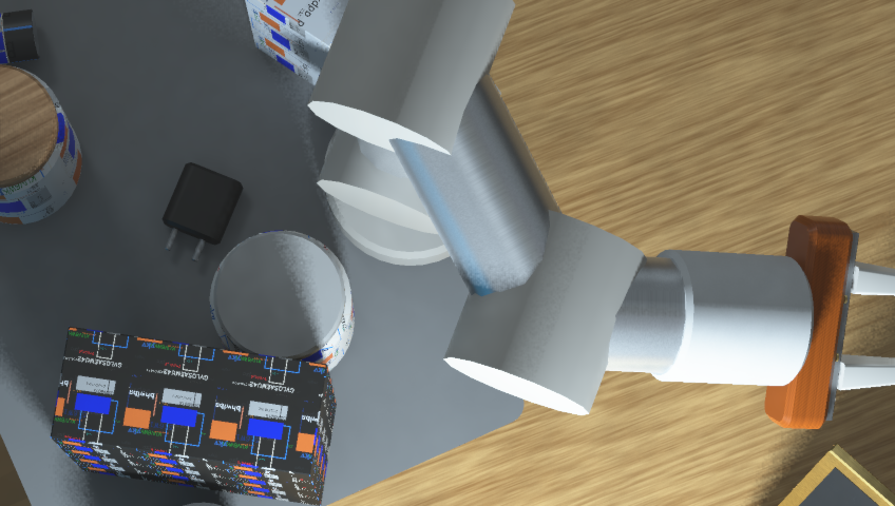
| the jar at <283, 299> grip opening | 0.09 m. |
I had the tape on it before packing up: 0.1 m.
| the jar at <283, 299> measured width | 0.1 m. |
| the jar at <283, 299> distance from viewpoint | 2.42 m. |
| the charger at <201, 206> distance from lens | 2.53 m. |
